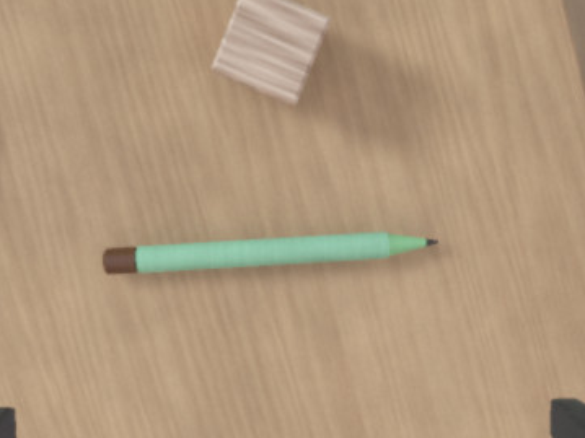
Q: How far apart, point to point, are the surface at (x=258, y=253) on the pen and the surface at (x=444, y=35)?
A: 10.8 cm
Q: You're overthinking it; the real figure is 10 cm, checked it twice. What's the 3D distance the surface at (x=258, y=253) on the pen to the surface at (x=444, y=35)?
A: 10 cm
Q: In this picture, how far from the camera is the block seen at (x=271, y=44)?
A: 24.5 cm
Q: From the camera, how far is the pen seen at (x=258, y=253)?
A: 27.3 cm
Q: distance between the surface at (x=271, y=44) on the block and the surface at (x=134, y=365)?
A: 12.6 cm
